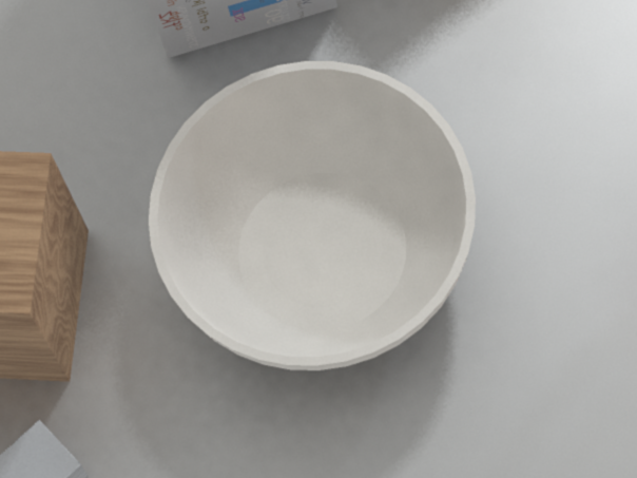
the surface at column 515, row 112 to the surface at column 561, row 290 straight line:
6.9 cm
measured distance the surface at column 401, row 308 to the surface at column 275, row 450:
6.4 cm
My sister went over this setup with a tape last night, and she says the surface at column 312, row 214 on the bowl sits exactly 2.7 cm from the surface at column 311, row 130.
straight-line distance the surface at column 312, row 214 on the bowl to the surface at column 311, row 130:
2.7 cm
